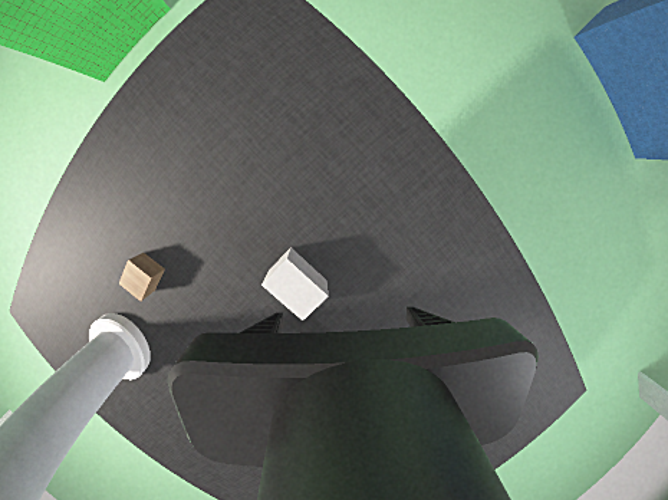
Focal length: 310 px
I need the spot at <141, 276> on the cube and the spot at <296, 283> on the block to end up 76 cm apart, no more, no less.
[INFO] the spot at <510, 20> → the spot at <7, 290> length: 293.9 cm.
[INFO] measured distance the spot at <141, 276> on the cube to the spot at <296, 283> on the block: 16.2 cm.
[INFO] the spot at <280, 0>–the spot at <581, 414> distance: 265.2 cm.
